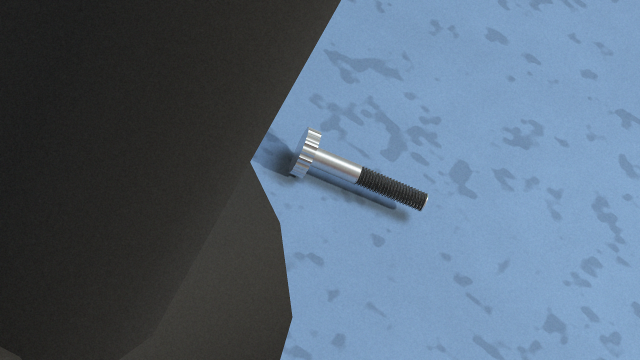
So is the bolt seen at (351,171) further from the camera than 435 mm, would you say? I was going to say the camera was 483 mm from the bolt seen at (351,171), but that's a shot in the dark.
yes
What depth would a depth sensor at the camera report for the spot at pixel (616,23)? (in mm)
657
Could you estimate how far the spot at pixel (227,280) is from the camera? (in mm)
307
